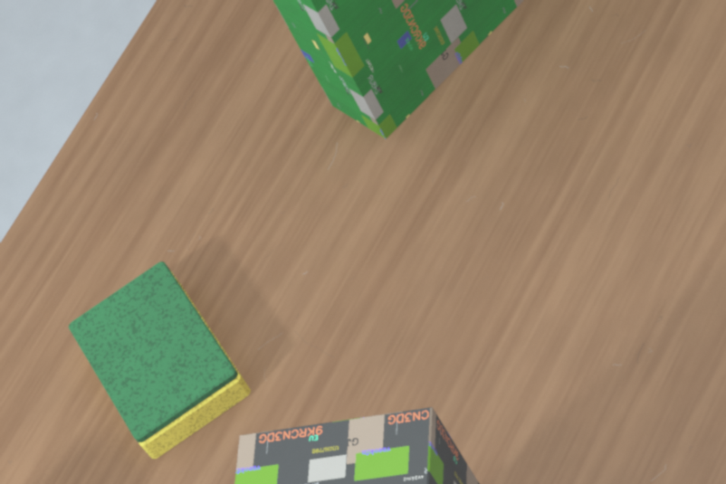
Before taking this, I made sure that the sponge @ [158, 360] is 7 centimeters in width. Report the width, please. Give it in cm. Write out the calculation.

Physical span = 7.0 cm (as stated)
Answer: 7.0 cm
